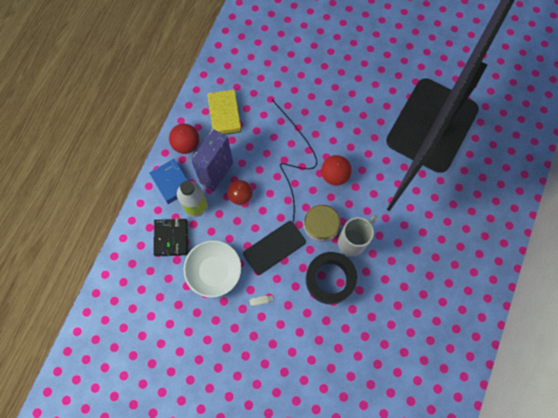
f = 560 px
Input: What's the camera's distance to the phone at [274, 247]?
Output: Approx. 1.32 m.
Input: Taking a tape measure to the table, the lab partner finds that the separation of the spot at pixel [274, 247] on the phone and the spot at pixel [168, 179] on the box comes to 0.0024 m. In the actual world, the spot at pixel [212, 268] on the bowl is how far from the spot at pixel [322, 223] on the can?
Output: Approx. 0.28 m.
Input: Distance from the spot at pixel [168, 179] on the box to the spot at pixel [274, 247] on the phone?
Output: That 0.0024 m doesn't fit this picture. I'd estimate 0.3 m.
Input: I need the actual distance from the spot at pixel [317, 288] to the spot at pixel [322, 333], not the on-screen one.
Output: Approx. 0.11 m.
